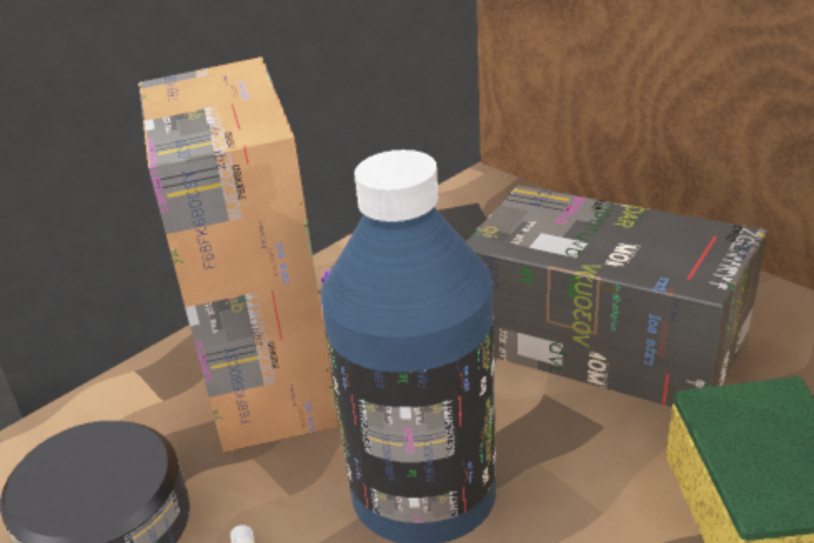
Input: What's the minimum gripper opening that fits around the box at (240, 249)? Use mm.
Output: 60 millimeters
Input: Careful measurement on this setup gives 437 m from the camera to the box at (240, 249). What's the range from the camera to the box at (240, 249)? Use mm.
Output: It looks closer to 437 millimeters, so I'd double-check that 437 m.
